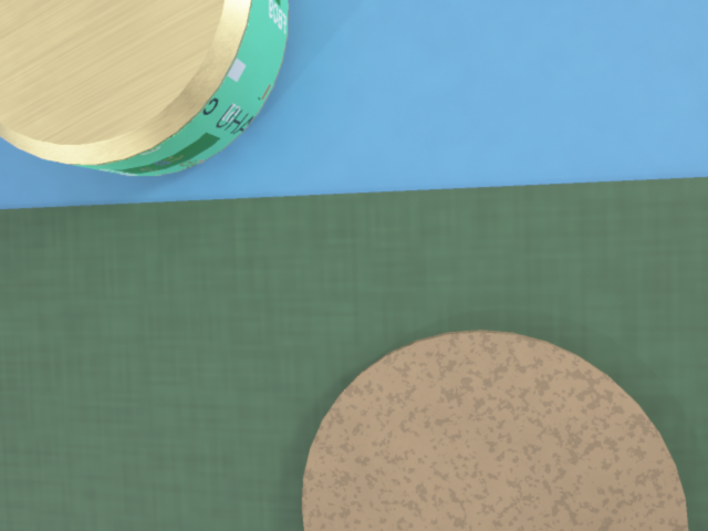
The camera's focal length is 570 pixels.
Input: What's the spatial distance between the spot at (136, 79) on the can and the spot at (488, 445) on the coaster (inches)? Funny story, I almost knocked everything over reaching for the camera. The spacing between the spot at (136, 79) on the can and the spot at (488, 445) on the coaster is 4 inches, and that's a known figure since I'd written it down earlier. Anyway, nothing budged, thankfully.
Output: It comes to 4 inches.
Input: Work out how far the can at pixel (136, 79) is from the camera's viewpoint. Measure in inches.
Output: 4 inches from the camera.
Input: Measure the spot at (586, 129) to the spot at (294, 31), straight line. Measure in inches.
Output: 3 inches
